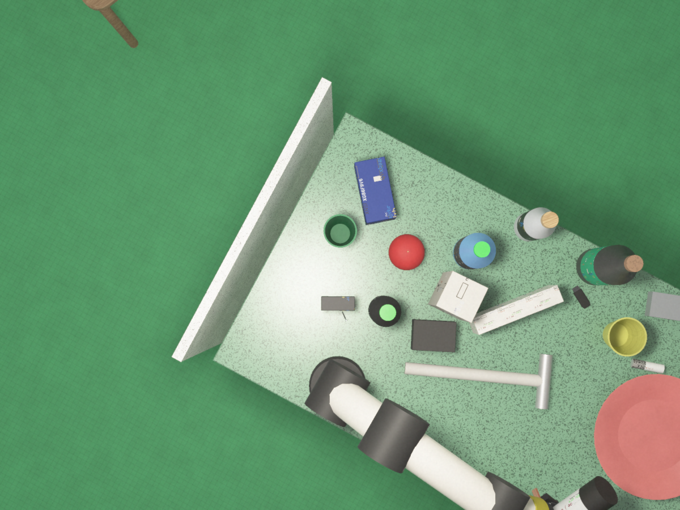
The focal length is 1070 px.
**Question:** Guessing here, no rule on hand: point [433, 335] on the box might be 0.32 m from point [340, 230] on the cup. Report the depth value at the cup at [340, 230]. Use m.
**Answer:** 2.2 m.

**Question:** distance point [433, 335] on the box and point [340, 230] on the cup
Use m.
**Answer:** 0.29 m.

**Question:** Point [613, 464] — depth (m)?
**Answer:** 2.17 m.

